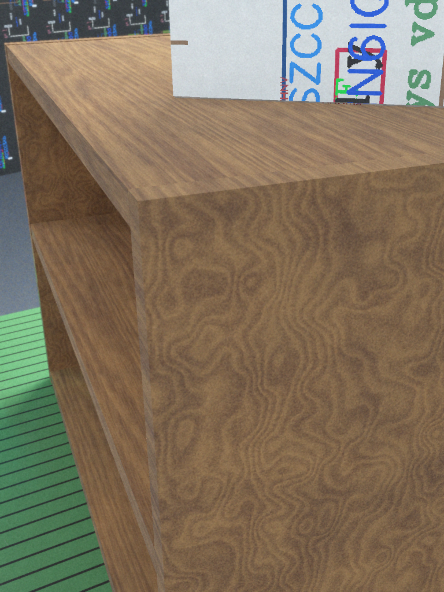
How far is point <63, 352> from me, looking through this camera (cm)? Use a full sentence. The depth of point <63, 352> is 64.8 cm.
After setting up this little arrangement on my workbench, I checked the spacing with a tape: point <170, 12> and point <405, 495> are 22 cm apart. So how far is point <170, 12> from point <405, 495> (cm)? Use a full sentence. Point <170, 12> and point <405, 495> are 22 cm apart.
